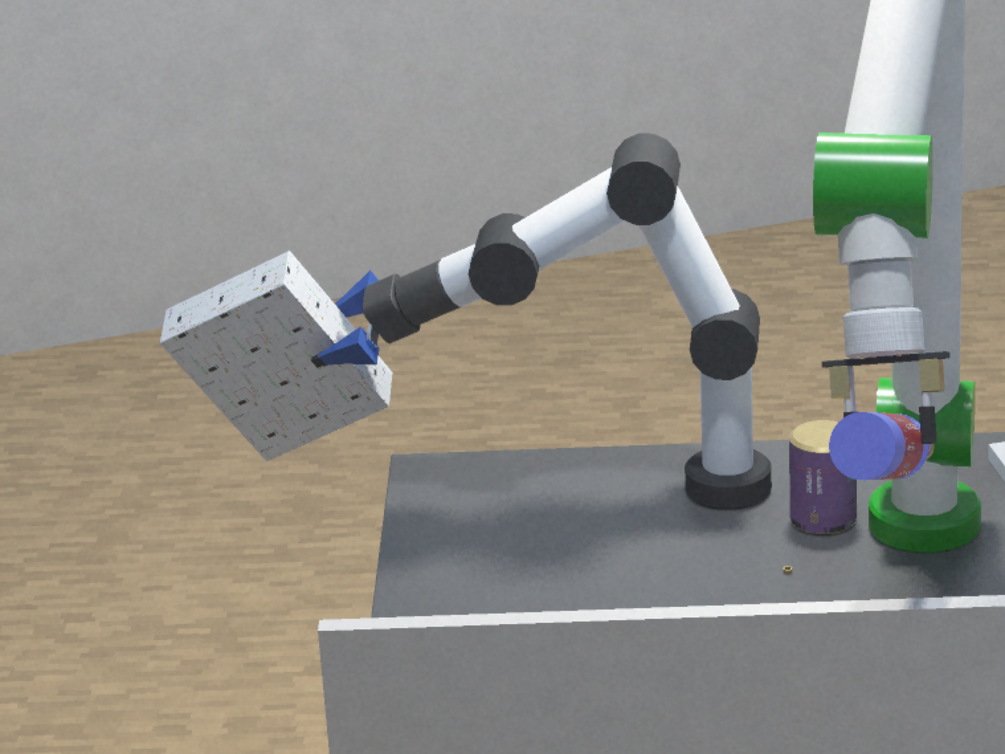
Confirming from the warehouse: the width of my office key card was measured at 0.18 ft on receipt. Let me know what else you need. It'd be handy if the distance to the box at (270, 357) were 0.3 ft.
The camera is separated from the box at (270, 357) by 11.1 ft.
